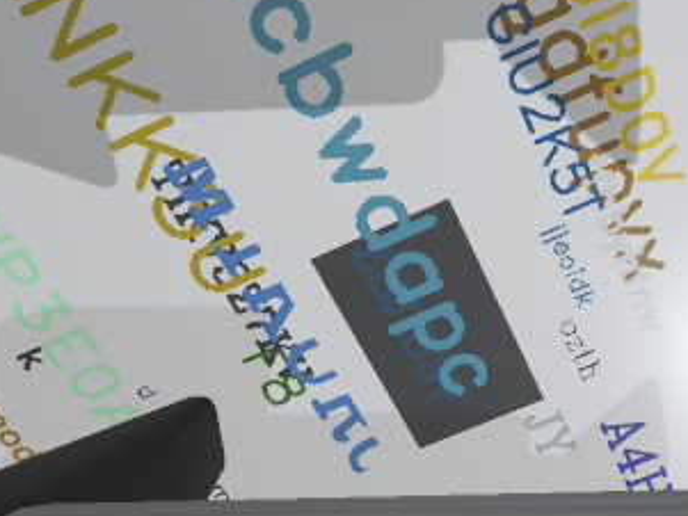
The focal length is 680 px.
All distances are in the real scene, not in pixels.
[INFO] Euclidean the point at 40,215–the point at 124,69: 0.041 m
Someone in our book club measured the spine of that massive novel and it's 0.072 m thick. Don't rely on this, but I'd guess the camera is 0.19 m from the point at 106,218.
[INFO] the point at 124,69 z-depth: 0.161 m
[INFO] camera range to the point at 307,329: 0.174 m
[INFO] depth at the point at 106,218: 0.173 m
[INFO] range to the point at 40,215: 0.176 m
